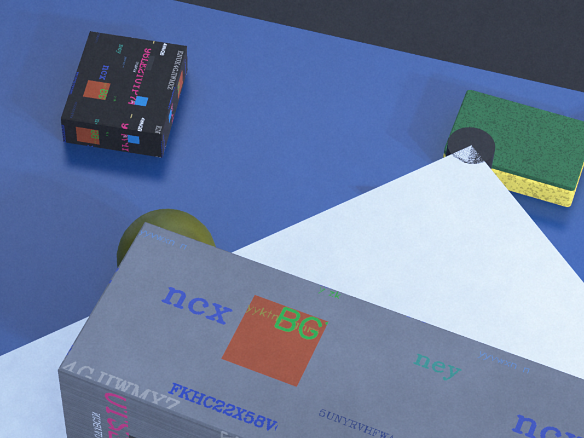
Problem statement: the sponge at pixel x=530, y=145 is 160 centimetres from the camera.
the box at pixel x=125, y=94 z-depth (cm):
161.7
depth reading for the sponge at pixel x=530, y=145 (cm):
160
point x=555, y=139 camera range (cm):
160.6
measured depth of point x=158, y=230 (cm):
81.5
